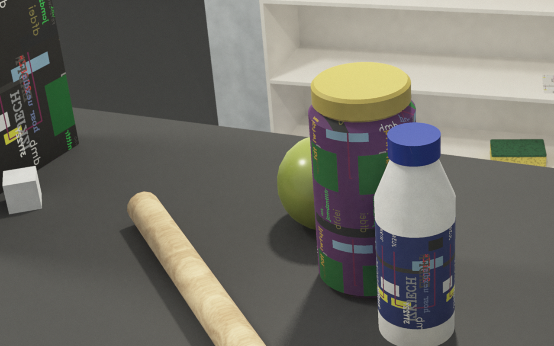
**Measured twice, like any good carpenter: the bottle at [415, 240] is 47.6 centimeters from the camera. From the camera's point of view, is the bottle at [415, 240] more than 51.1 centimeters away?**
no

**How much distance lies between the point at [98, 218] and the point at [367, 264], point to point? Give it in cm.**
20 centimeters

